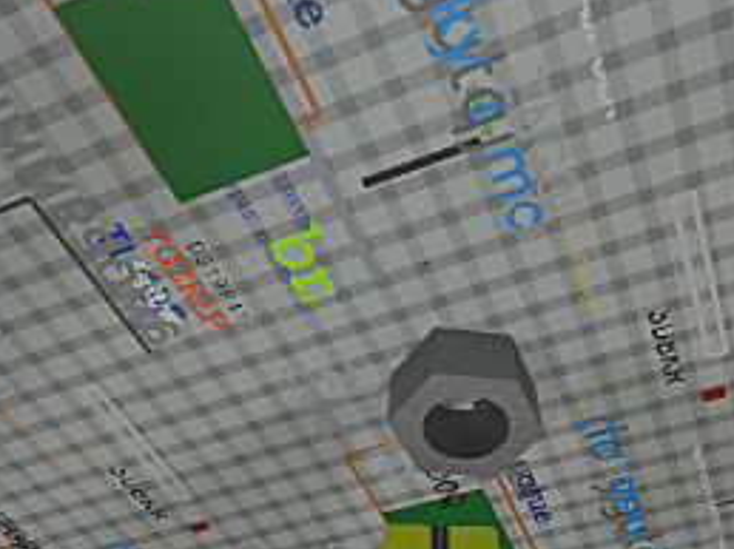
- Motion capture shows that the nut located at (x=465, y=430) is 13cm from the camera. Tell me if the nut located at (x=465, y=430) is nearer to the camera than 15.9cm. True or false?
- True
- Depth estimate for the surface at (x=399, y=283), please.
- 12cm
